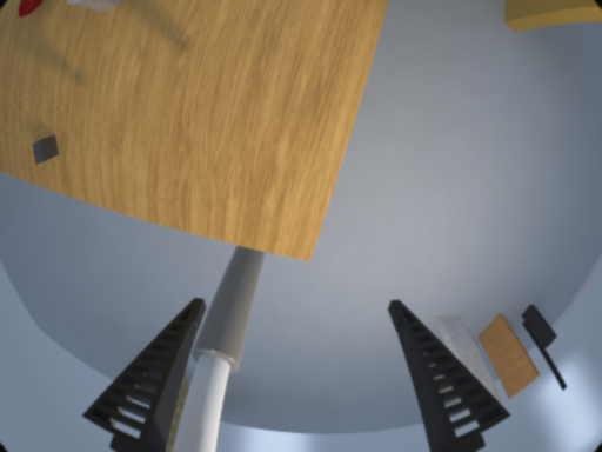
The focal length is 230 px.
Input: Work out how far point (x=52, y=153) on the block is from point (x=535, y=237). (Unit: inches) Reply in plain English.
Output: They're about 85.8 in apart.
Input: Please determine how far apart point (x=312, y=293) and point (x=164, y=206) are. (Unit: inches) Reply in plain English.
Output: My estimate is 41.4 in.
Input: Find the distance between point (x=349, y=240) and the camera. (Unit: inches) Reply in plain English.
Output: It's roughly 40.6 in from the lens.
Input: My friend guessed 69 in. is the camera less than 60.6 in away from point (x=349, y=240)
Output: Yes.
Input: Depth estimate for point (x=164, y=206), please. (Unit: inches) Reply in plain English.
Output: 8.9 in from the camera.
